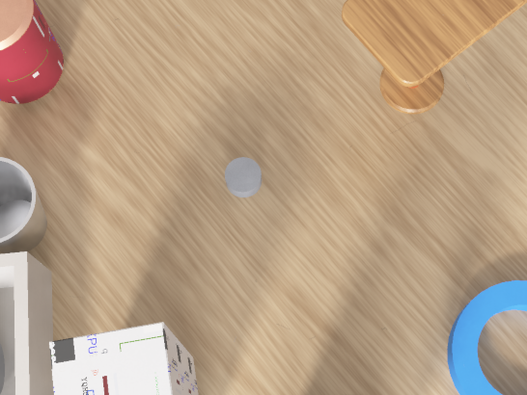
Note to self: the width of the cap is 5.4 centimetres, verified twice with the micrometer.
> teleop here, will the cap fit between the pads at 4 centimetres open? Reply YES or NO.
NO
